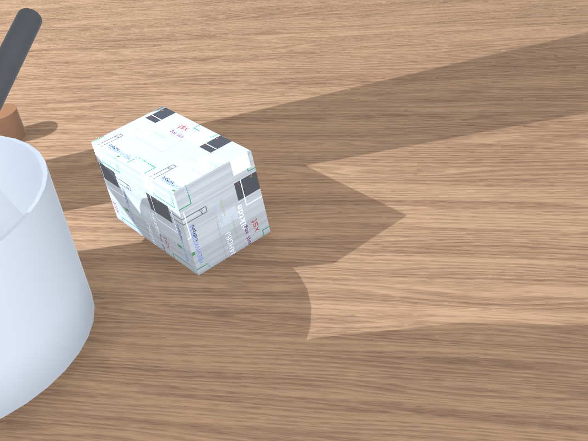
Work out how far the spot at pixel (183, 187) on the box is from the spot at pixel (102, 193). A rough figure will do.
0.19 metres
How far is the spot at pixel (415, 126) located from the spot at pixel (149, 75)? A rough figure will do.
0.33 metres
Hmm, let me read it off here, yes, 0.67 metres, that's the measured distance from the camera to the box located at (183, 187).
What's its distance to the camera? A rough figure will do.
0.67 metres
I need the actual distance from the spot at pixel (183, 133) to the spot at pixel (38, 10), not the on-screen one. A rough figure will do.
0.61 metres
